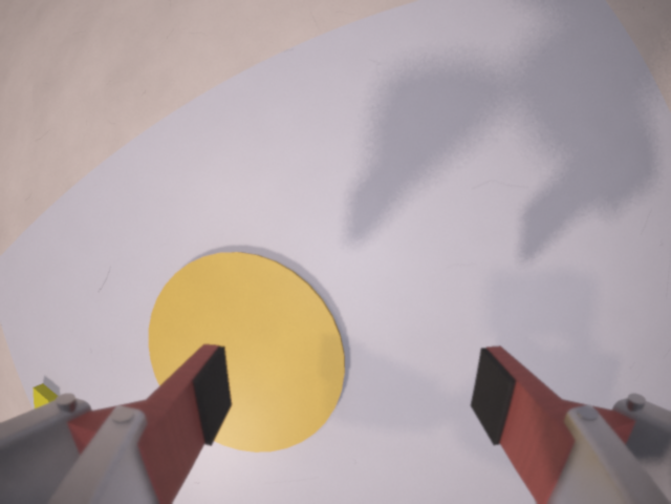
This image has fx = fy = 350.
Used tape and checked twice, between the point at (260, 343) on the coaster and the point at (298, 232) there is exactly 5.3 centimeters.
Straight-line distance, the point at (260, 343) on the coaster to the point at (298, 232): 5.3 centimeters.
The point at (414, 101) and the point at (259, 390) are 15.1 centimeters apart.
